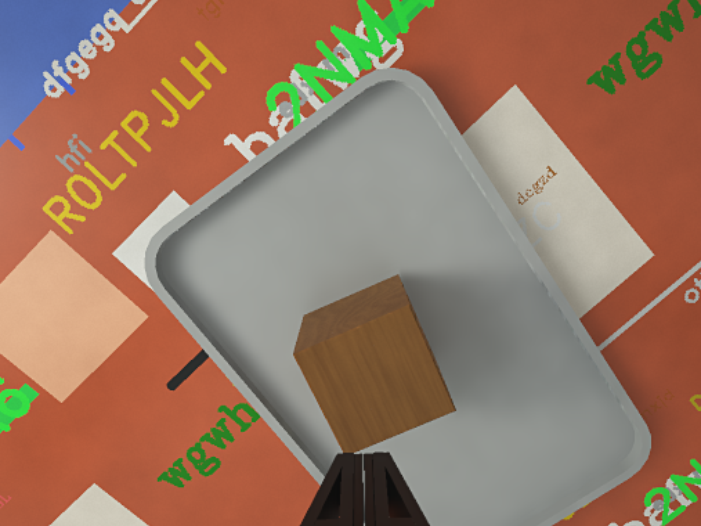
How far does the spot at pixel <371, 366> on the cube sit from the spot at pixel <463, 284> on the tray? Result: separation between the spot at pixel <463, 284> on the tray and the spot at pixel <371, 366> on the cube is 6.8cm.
I'll go with the given 6.8cm.
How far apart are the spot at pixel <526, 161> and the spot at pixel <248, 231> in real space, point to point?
I get 12.7cm.
